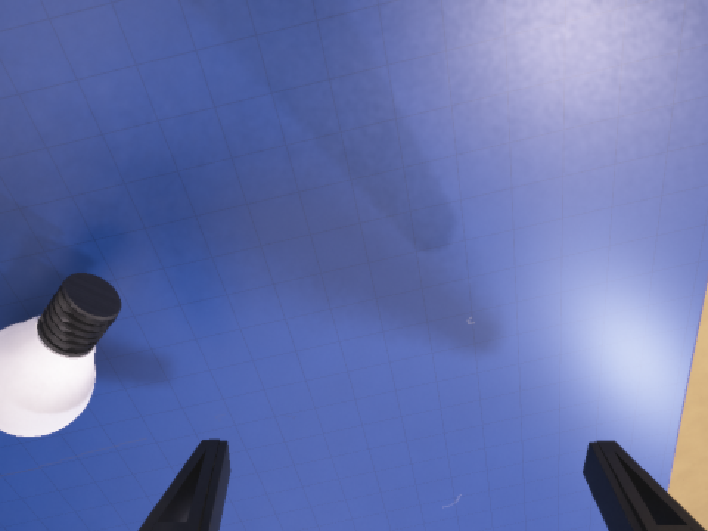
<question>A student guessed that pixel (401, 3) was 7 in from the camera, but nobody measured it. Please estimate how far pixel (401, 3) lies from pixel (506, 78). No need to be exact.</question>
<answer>1 in.</answer>
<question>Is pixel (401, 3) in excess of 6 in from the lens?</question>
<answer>No.</answer>
